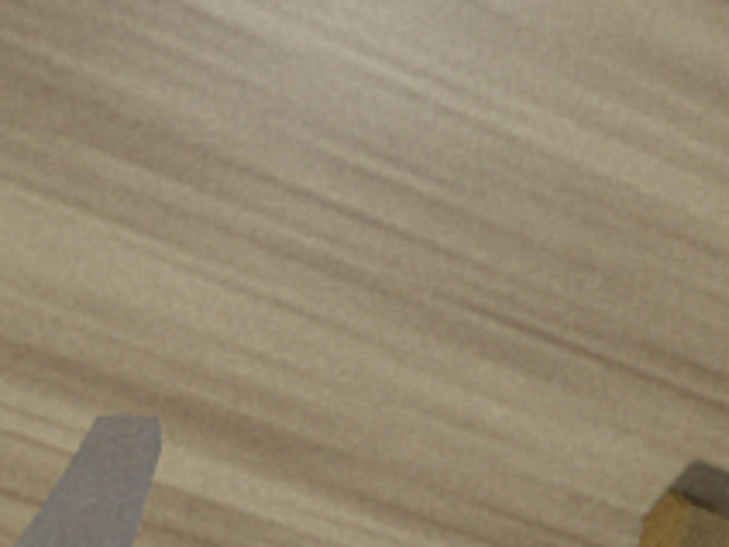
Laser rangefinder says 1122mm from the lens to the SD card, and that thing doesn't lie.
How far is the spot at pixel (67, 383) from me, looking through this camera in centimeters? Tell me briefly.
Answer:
23.1cm from the camera.
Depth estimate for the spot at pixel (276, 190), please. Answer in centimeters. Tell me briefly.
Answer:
Around 20.5cm.
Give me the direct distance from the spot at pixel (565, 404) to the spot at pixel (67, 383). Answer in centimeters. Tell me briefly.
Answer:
Somewhere around 7.8cm.
